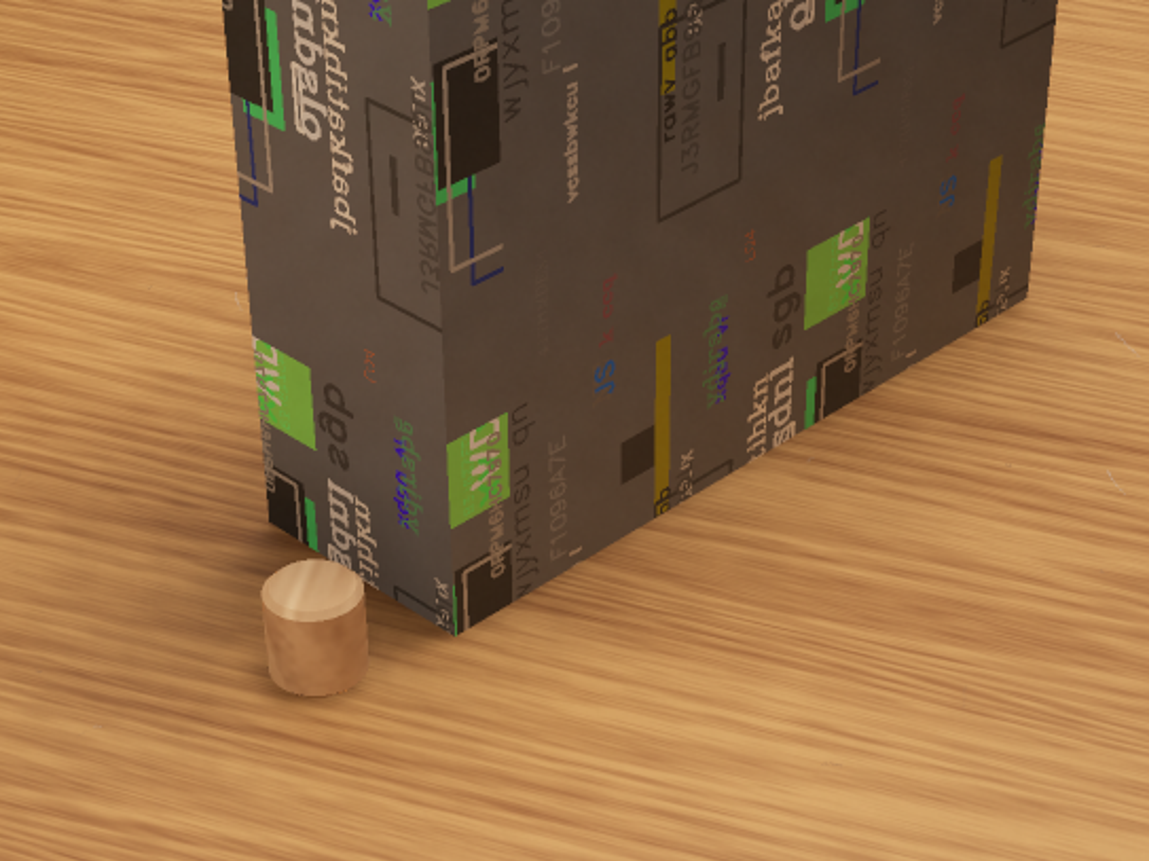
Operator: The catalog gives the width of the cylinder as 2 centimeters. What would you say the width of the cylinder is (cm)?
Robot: 2 cm.
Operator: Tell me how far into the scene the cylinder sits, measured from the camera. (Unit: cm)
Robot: 55.6 cm.
